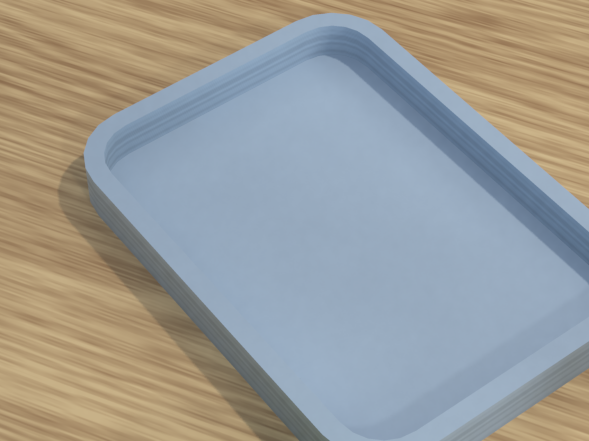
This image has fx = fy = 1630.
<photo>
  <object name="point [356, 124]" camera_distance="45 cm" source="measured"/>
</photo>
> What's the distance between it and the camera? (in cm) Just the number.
45
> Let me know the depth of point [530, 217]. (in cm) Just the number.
42.8
